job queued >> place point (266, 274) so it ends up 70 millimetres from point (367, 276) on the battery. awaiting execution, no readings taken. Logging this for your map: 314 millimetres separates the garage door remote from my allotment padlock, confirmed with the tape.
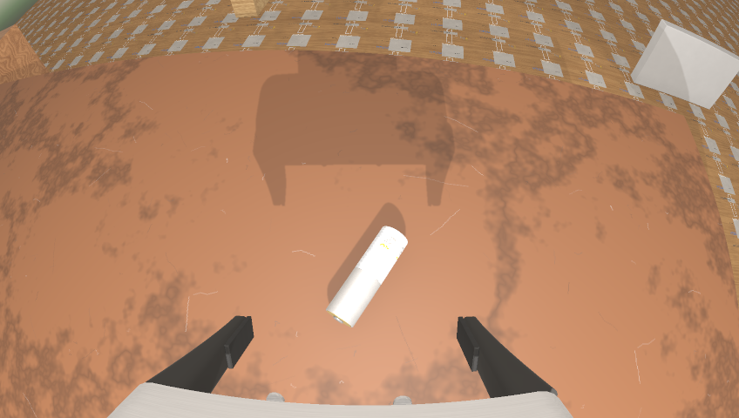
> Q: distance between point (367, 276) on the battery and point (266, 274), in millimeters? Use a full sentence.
Measured in 3D, the distance from point (367, 276) on the battery to point (266, 274) is 77 millimetres.
